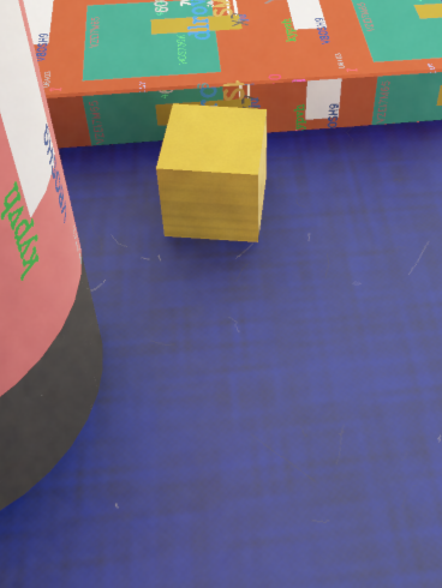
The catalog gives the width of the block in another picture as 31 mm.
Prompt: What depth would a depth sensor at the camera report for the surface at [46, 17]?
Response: 293 mm

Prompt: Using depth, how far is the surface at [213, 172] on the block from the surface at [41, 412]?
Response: 81 mm

